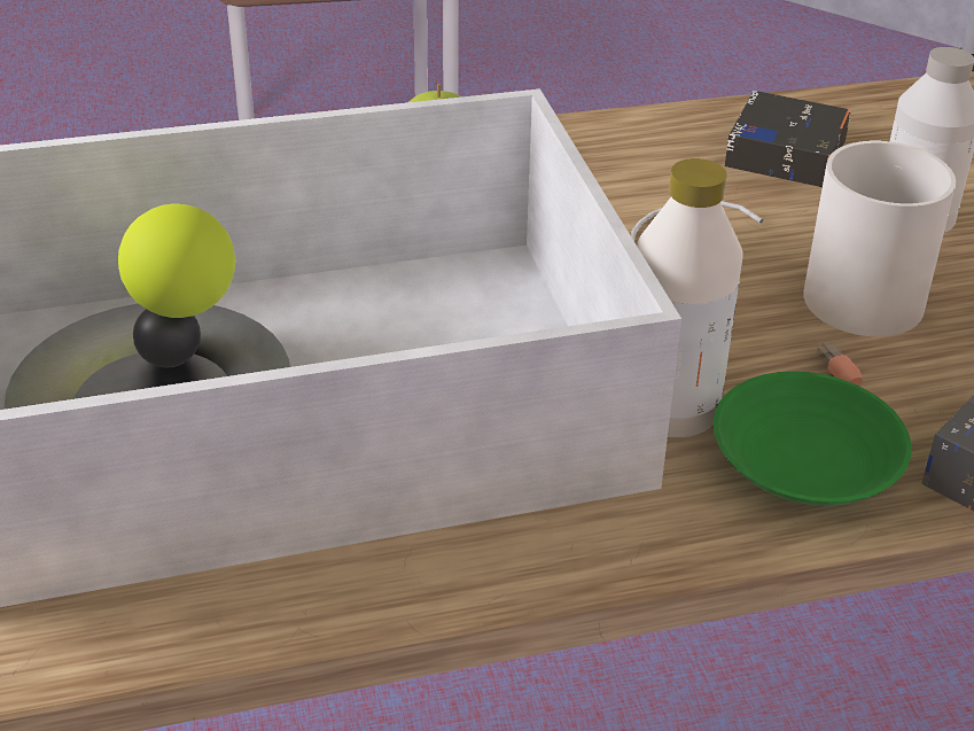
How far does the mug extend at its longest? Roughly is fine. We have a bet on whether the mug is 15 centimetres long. 13 centimetres
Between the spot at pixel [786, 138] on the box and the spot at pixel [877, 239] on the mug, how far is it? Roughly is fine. 21 centimetres
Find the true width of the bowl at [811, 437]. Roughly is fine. 11 centimetres
